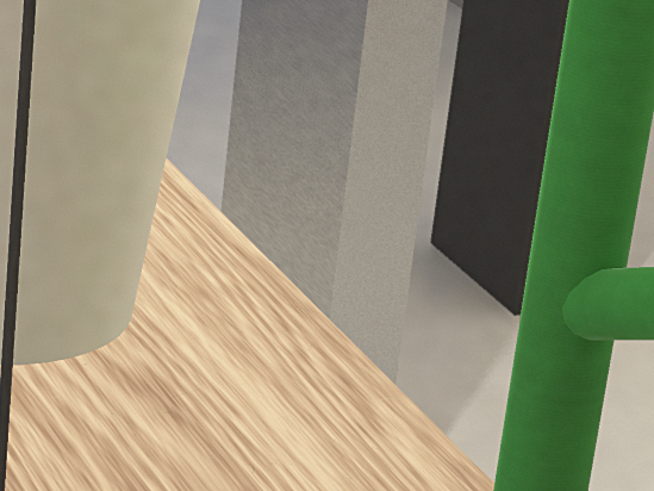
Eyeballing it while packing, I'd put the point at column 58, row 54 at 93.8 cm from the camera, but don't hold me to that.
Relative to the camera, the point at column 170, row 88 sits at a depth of 48.4 cm.
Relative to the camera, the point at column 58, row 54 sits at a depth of 45.6 cm.
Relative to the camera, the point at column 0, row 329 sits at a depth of 48.4 cm.
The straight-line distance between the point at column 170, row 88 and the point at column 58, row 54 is 3.4 cm.
